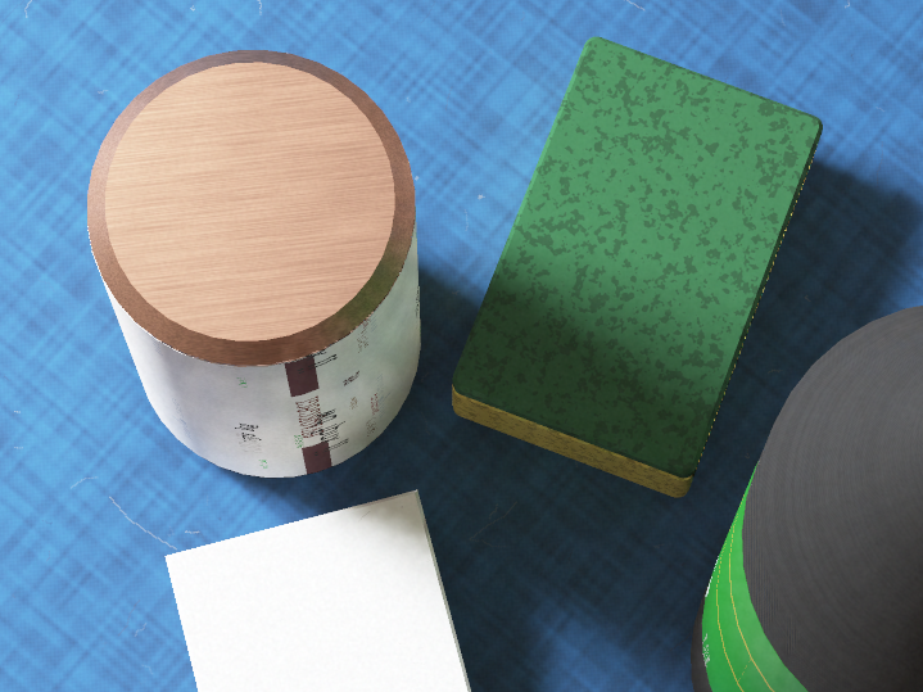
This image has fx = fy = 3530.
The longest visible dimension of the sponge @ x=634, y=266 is 9.3 centimetres.
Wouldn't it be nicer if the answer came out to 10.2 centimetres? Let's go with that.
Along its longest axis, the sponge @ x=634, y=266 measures 9.3 centimetres.
